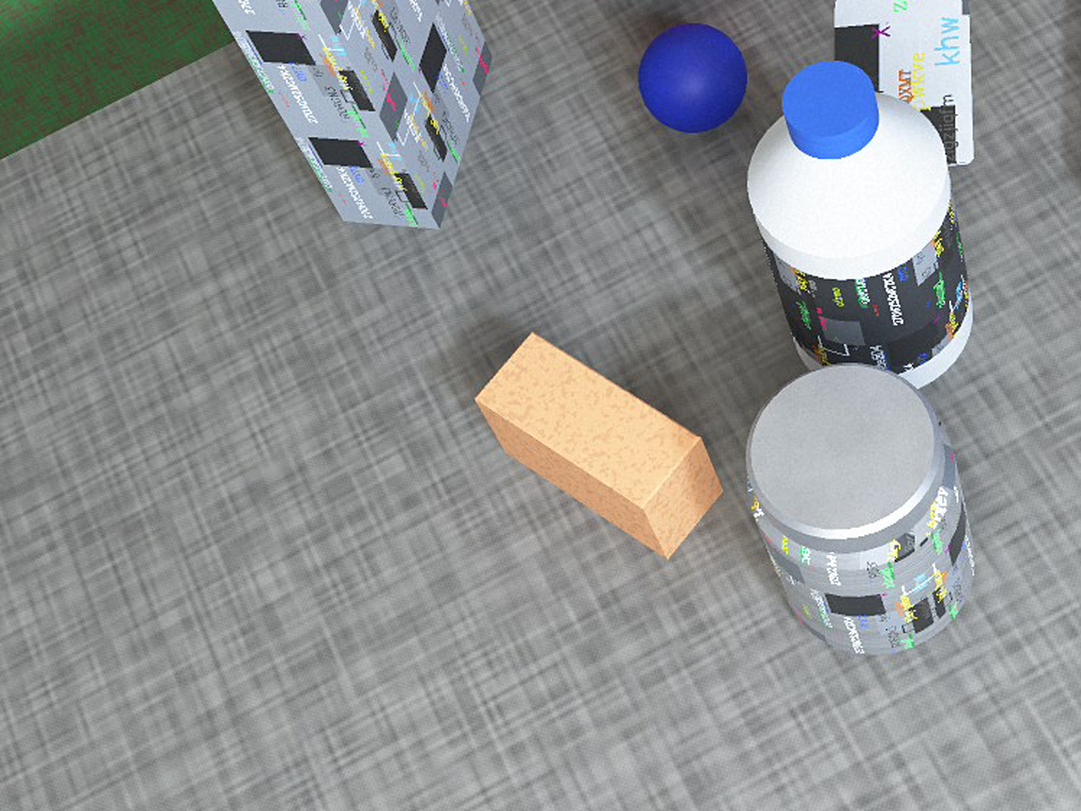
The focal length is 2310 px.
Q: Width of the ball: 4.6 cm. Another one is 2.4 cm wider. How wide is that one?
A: 7 cm
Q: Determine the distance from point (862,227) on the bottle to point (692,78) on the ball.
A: 17 cm
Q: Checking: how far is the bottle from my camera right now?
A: 84.1 cm
